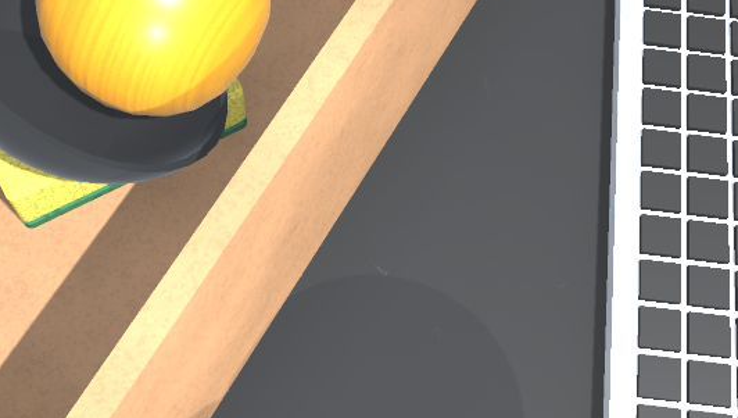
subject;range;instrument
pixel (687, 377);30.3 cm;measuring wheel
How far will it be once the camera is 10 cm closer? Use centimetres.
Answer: 20.3 cm
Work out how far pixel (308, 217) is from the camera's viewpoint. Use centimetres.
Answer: 28.9 cm
